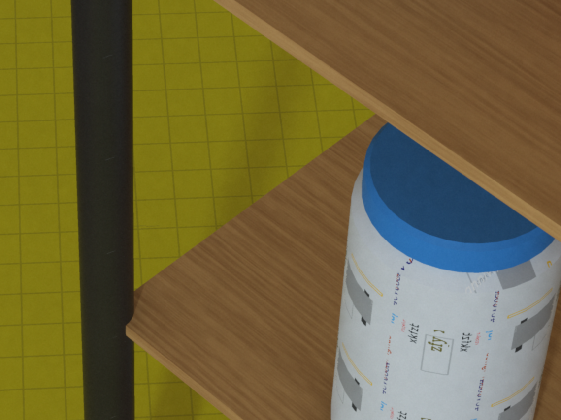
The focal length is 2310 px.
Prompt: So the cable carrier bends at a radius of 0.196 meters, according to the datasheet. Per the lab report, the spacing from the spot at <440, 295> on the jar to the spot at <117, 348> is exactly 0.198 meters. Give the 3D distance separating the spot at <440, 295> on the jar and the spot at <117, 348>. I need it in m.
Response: From what you told me, 0.198 meters.

